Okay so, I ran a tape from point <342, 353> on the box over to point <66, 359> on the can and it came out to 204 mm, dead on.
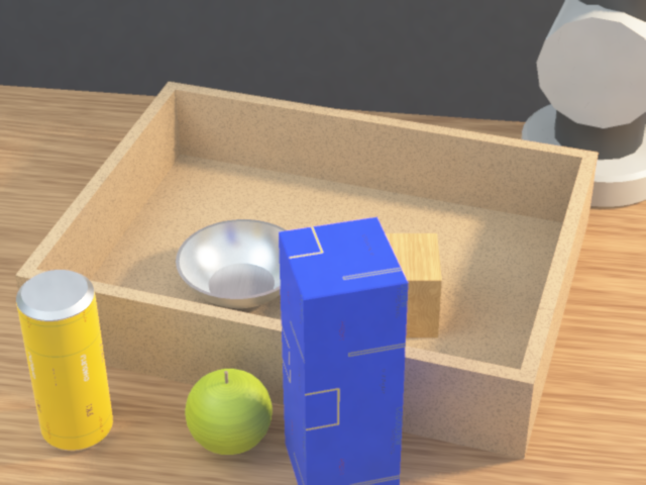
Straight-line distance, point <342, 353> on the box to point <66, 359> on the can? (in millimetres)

204 millimeters

